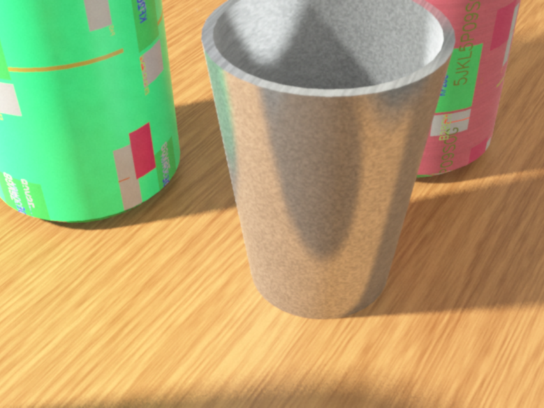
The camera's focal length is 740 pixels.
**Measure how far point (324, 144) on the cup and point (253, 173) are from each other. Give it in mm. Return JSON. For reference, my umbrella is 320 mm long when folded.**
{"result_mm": 26}

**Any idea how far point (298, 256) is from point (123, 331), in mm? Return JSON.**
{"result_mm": 62}

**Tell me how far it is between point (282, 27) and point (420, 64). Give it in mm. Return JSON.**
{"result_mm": 43}

